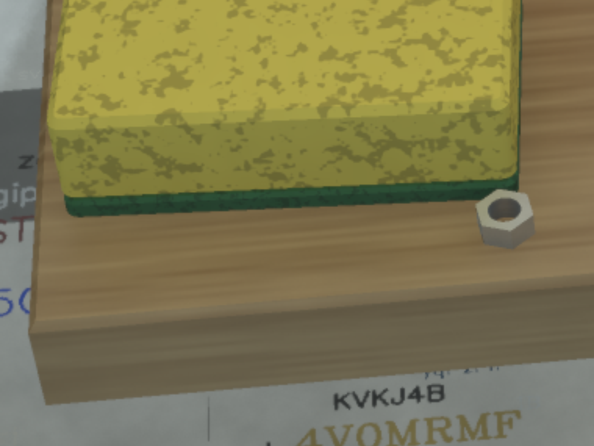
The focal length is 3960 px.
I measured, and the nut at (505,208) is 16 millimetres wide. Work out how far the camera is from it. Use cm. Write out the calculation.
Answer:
Real size: about 1.6 cm (your figure)
Endpoints: (478, 225), (531, 212)
Size in pixels = sqrt((531 - 478)^2 + (225 - 212)^2) = 55 px
Distance = focal length * real size / size in pixels = 3960 * 1.6 / 55 = 115.2 cm
